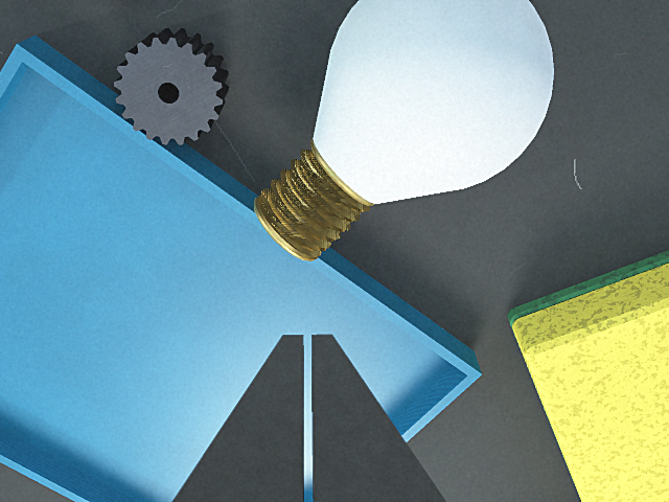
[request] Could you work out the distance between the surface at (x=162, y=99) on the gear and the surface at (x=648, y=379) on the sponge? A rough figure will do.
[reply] 18 centimeters
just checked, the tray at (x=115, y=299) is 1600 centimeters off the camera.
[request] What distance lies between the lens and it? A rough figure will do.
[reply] That 1600 centimeters doesn't fit this picture. I'd estimate 24 centimeters.
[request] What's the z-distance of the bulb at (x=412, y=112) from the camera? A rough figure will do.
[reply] 16 centimeters
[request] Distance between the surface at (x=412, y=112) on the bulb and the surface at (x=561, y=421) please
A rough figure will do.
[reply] 13 centimeters
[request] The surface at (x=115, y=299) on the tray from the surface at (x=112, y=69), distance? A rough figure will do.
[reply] 8 centimeters
